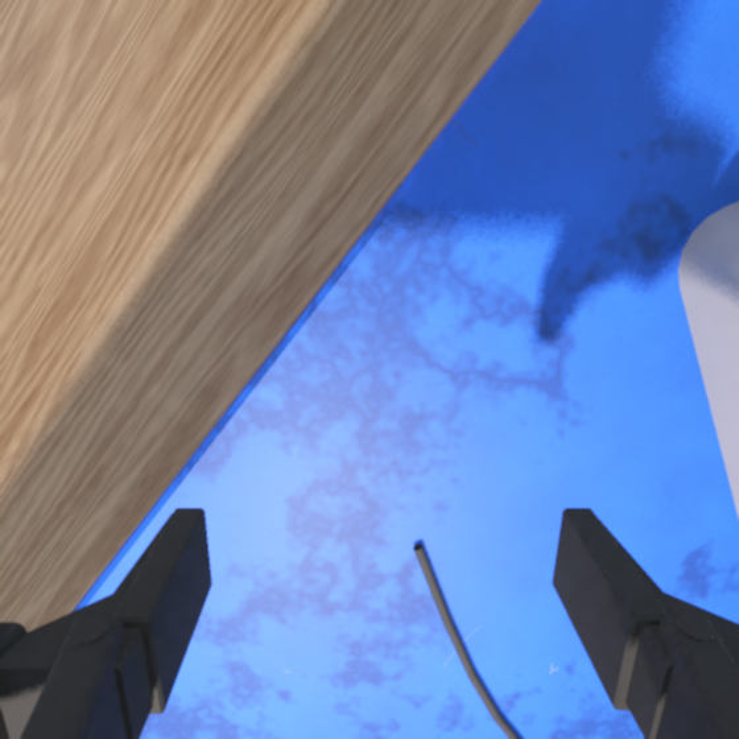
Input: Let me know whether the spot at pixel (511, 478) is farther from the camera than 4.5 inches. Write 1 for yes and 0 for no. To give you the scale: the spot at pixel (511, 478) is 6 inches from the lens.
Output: 1
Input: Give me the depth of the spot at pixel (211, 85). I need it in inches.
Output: 31.8
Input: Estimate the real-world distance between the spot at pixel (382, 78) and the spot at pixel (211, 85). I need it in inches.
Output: 10.3
